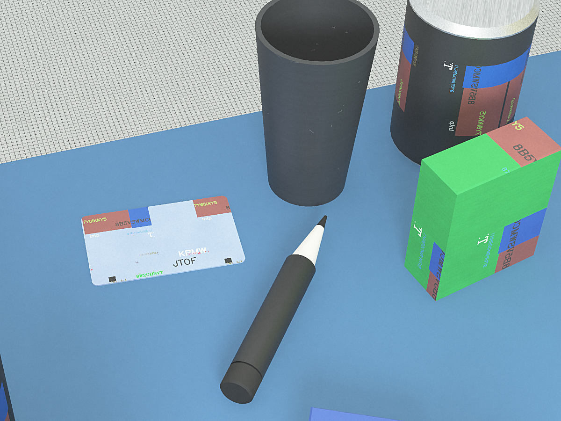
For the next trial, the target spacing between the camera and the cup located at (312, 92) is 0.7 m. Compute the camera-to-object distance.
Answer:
about 0.607 m
